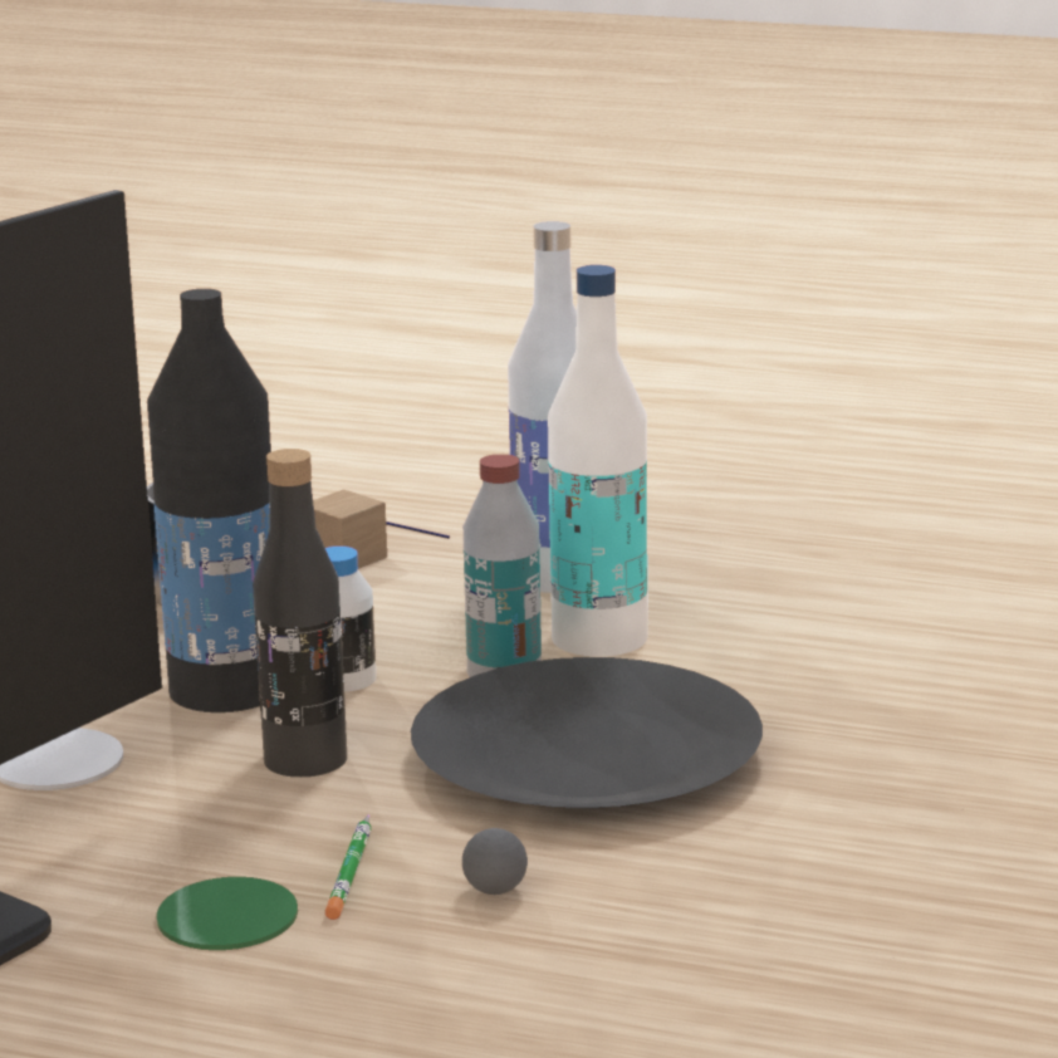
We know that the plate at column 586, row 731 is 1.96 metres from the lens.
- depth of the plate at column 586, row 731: 1.96 metres
